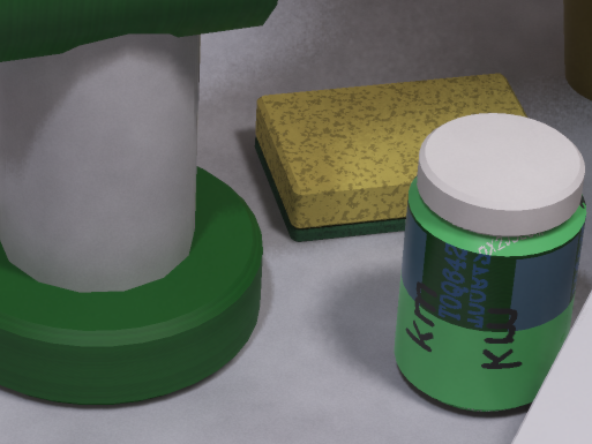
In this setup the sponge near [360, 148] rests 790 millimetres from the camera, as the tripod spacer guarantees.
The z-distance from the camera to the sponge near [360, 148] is 790 millimetres.
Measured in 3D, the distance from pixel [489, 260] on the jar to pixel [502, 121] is 45 millimetres.
